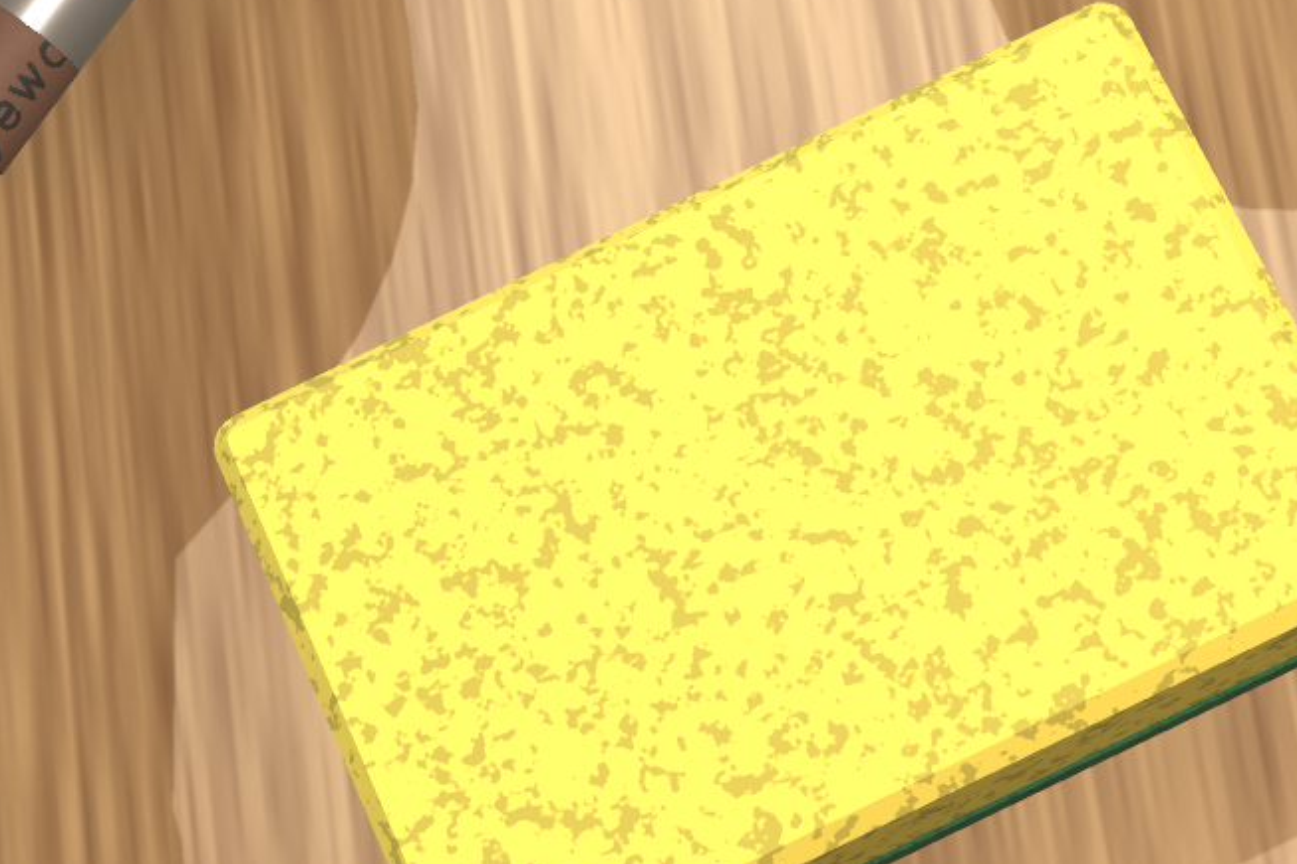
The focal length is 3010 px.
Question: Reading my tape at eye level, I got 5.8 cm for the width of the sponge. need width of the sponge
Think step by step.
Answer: Real size = 5.8 cm (your figure)
Answer: 5.8 cm
